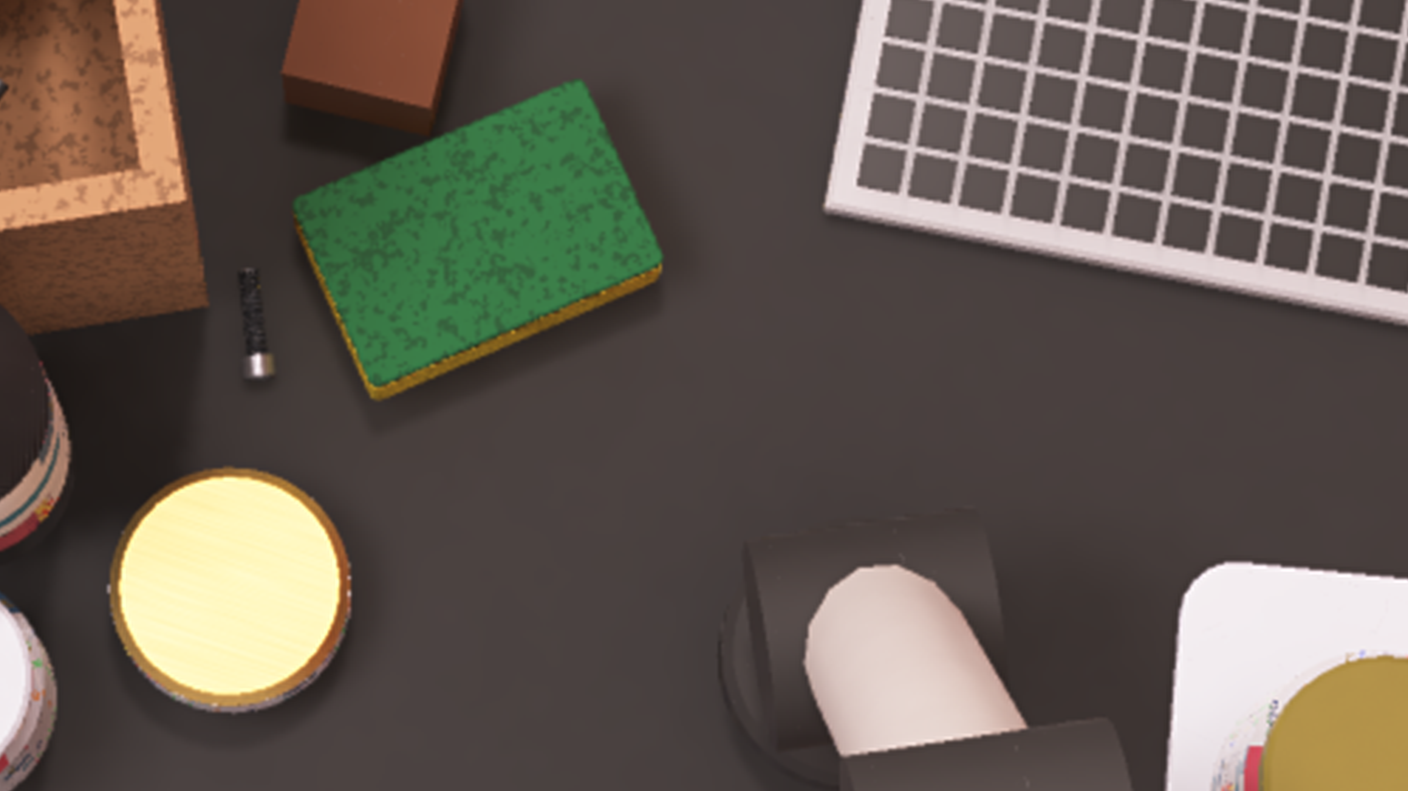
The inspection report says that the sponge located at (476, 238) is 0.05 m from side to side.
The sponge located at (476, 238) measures 0.05 m across.
